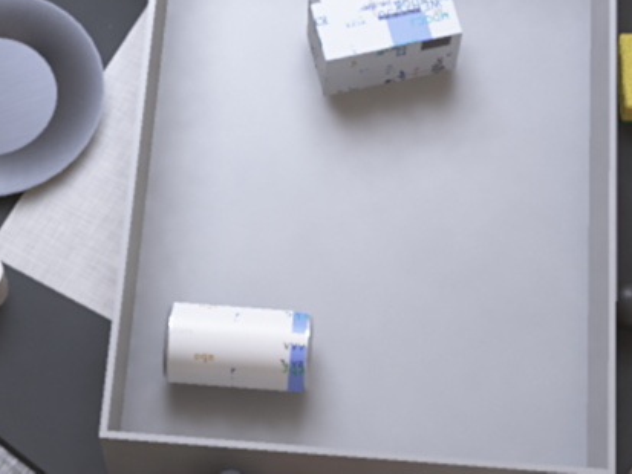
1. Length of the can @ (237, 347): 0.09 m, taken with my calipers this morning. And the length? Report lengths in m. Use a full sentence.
The span of the can @ (237, 347) along its longest direction is 0.09 m.
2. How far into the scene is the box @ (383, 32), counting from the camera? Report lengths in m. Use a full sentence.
The z-distance from the camera to the box @ (383, 32) is 1.34 m.
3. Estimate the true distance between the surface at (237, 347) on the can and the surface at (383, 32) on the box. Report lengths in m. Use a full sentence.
The Euclidean distance from the surface at (237, 347) on the can to the surface at (383, 32) on the box measures 0.23 m.
